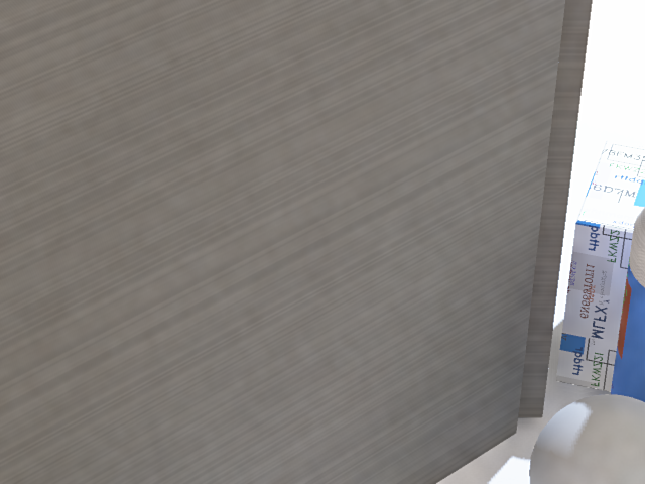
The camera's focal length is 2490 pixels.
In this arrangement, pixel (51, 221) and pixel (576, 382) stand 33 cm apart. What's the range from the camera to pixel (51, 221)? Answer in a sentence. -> The depth of pixel (51, 221) is 70.4 cm.
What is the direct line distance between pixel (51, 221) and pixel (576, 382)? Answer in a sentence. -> Taking depth into account, pixel (51, 221) and pixel (576, 382) are 33 cm apart.
